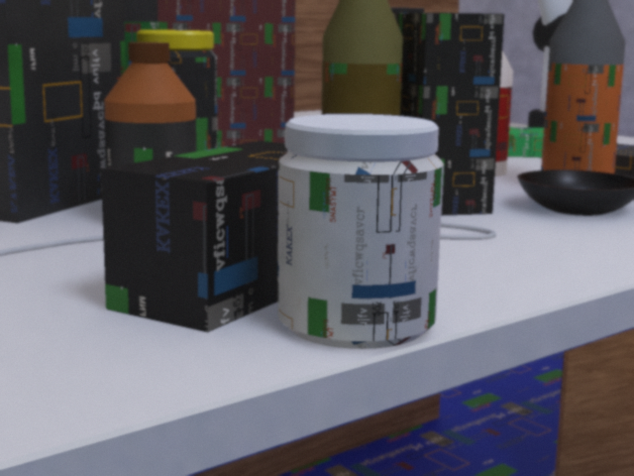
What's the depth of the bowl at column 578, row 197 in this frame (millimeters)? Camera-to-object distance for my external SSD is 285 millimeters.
762 millimeters

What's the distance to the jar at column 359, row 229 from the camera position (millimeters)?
446 millimeters

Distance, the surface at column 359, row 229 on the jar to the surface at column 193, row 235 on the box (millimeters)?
87 millimeters

